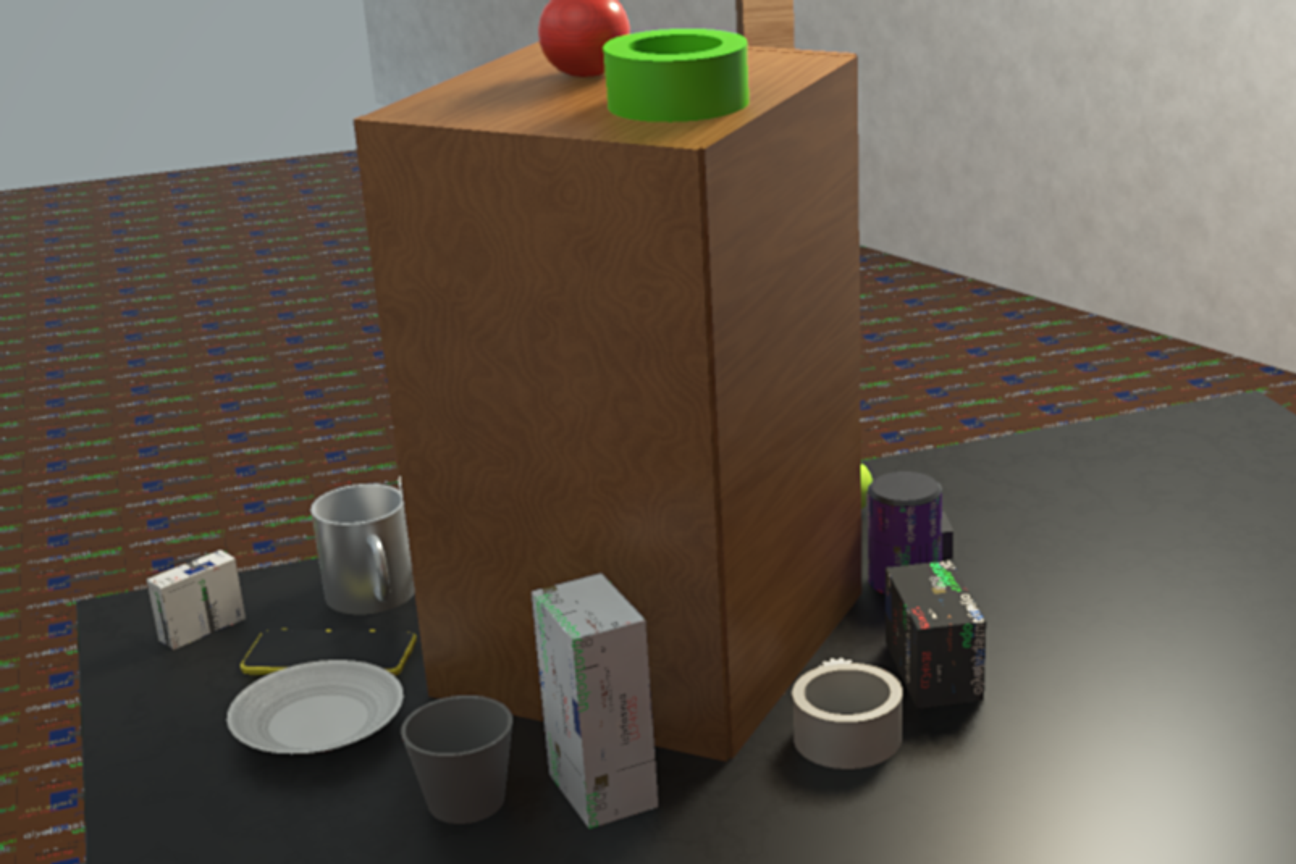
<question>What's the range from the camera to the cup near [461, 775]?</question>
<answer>1.5m.</answer>
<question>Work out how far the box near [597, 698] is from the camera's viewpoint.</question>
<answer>1.48m.</answer>
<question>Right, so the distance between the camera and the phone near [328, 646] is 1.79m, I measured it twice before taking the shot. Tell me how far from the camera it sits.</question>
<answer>1.79m.</answer>
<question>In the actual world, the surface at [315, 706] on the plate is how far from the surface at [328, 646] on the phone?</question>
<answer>0.1m.</answer>
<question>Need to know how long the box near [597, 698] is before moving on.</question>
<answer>0.2m.</answer>
